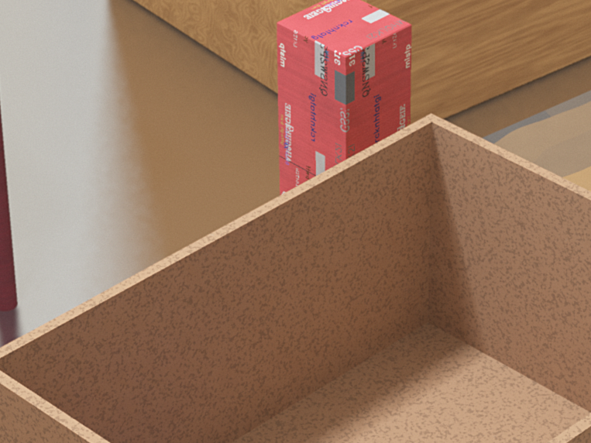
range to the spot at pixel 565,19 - 3.4 meters
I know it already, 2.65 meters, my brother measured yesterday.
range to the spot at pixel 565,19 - 2.65 meters
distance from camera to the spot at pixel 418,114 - 2.57 meters
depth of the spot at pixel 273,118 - 2.61 meters
